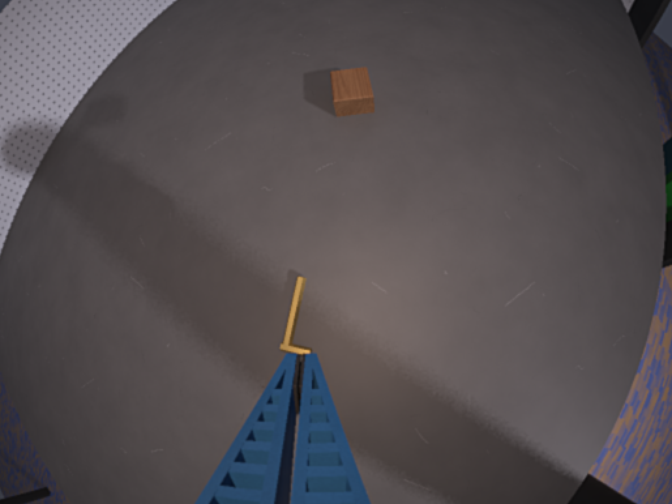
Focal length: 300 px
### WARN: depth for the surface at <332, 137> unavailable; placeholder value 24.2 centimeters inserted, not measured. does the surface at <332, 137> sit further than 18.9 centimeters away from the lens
yep

